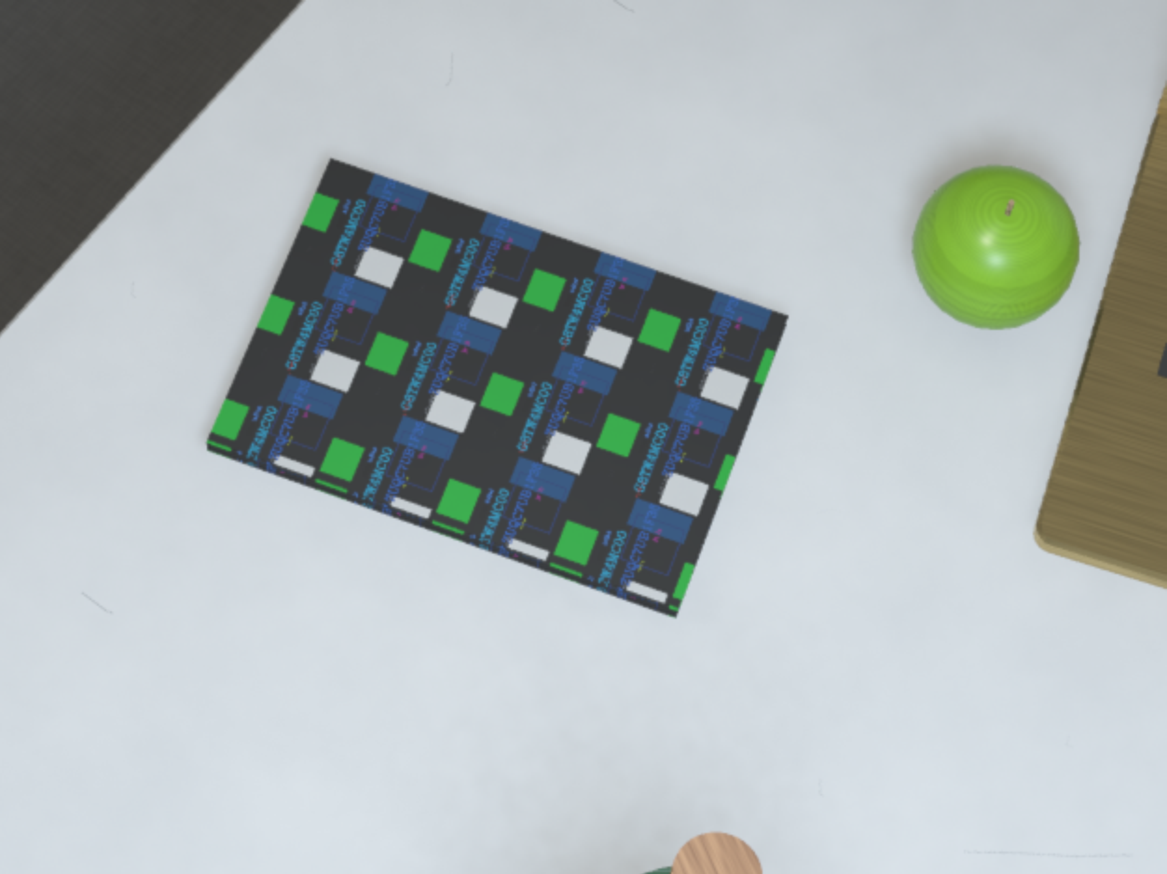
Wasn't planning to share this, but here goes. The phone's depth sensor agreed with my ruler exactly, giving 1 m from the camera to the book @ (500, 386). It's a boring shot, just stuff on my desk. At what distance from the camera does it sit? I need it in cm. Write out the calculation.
Depth = 100.0 cm, as given
There's nothing to calculate: the depth is 100.0 cm.
